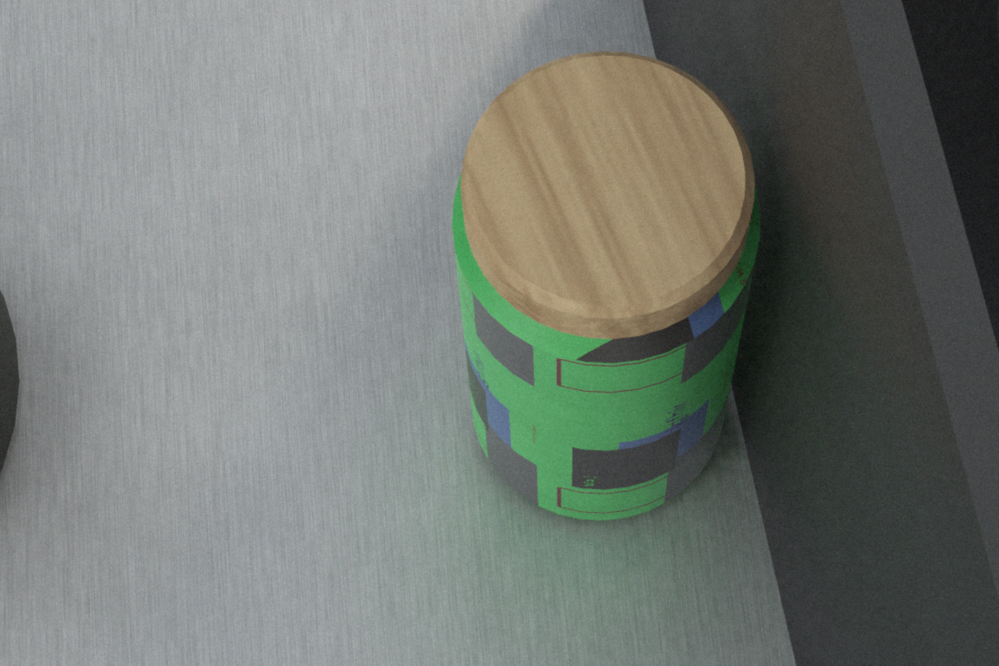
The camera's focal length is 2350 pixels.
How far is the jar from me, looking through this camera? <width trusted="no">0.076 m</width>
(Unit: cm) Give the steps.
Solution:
Actual size ≈ 6.1 cm
Edges: (455, 256), (743, 313)
Size in pixels = √((743 - 455)² + (313 - 256)²) = 294 px
Distance = focal length × actual size / size in pixels = 2350 × 6.1 / 294 = 48.8 cm
